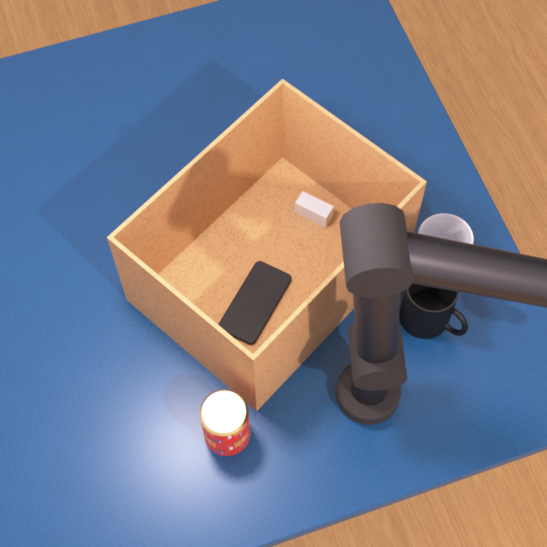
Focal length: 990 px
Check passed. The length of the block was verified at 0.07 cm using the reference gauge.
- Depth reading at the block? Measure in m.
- 1.73 metres
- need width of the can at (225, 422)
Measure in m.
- 0.07 metres
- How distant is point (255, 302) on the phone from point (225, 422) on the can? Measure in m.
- 0.27 metres
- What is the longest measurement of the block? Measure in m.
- I think there's been a mix-up: it looks like 0.07 metres, not 0.07 cm.
